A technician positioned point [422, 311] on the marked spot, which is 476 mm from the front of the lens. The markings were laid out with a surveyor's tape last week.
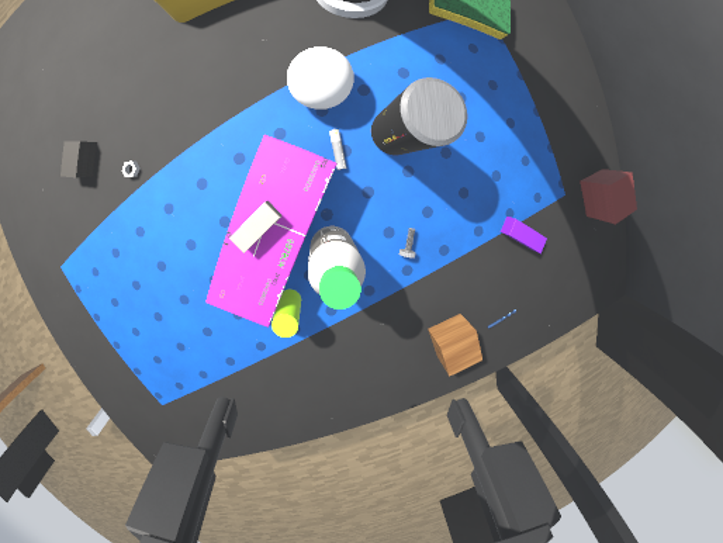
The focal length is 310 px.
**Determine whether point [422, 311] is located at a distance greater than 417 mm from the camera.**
Yes.

